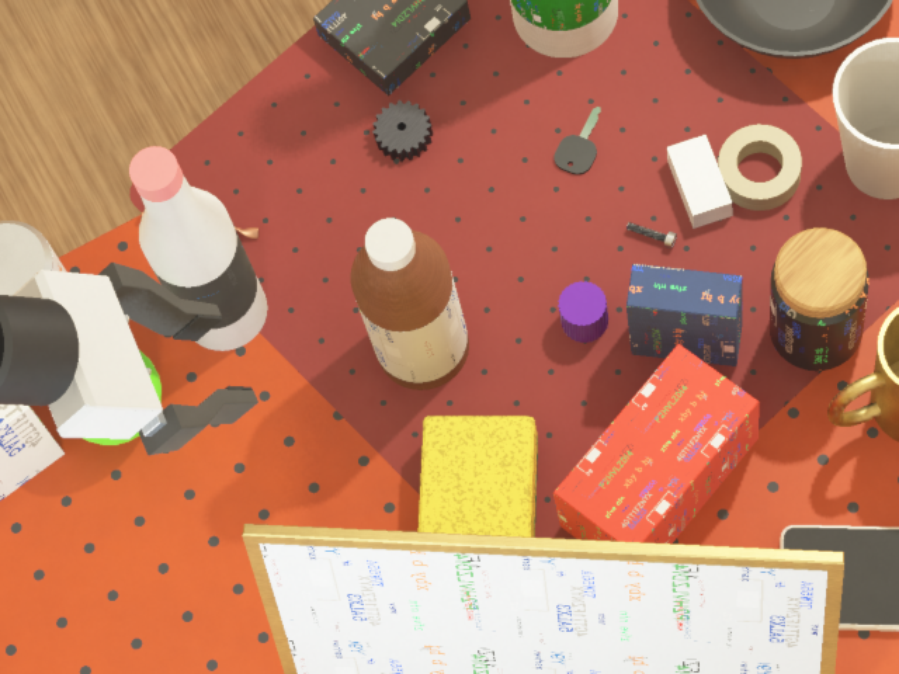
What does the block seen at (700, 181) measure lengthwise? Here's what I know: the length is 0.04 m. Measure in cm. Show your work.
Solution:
True span ≈ 4.0 cm (as stated)
No estimate is needed, so the answer is 4.0 cm.
